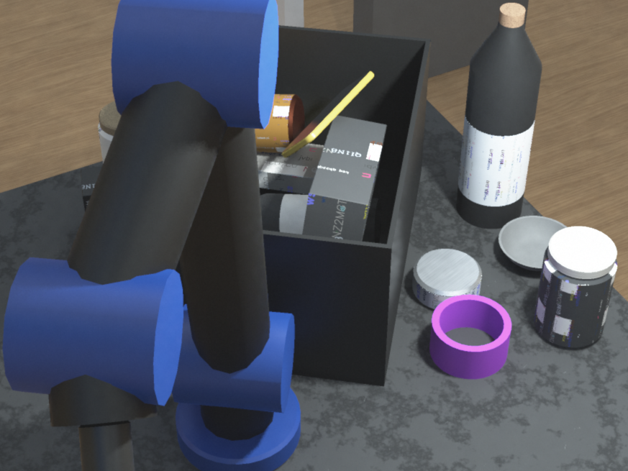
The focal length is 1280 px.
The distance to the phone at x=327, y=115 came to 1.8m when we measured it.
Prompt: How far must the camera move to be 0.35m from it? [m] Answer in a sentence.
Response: That would be 1.45m.

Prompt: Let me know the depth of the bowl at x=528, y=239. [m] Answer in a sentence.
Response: Seen from the camera, the bowl at x=528, y=239 lies at a depth of 1.96m.

